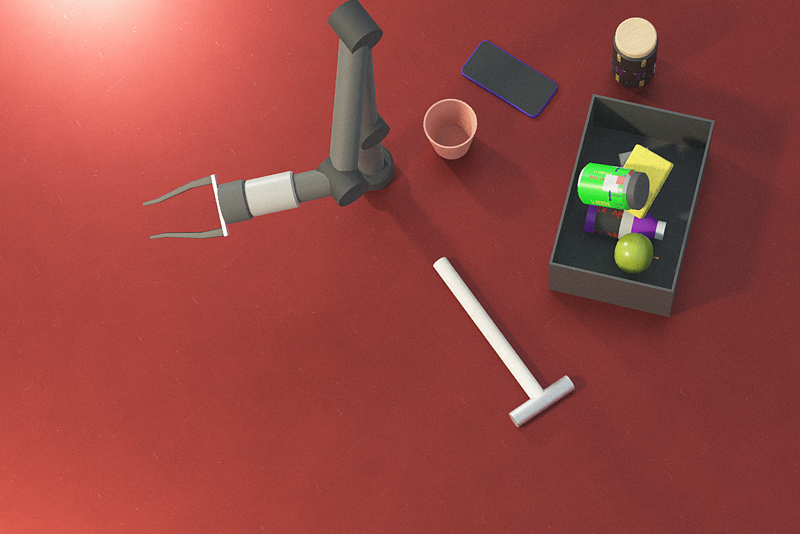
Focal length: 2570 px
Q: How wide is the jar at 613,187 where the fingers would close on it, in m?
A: 0.06 meters
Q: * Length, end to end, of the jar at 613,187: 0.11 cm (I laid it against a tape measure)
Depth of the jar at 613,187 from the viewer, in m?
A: 4.04 meters
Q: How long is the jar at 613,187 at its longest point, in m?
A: Roughly 0.11 meters. The 0.11 cm figure must have the wrong number or unit.
